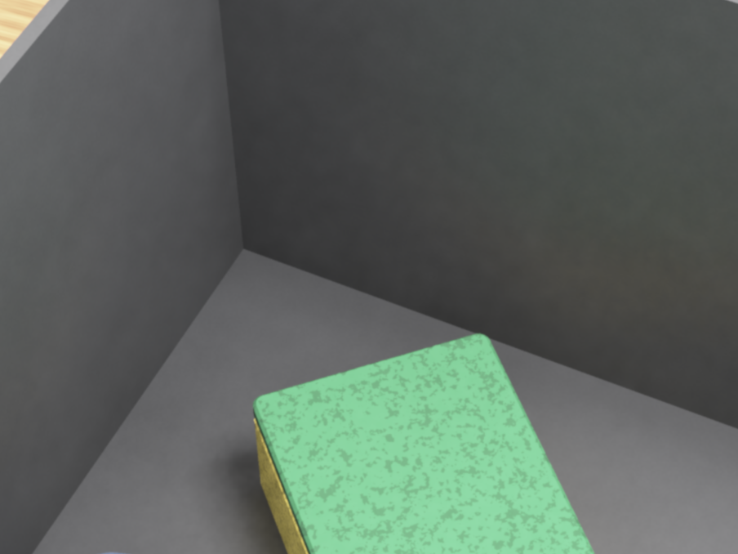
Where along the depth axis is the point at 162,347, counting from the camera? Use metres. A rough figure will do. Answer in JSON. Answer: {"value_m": 0.71}
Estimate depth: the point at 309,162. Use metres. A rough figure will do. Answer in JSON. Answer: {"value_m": 0.69}
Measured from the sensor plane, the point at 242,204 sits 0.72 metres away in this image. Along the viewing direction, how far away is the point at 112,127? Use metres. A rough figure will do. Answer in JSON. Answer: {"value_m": 0.62}
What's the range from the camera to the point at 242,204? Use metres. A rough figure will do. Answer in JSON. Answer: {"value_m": 0.72}
